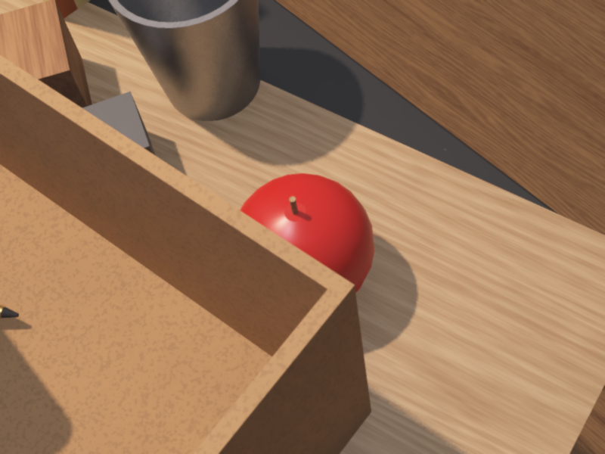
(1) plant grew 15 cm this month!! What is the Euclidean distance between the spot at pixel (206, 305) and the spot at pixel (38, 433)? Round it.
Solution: 9 cm
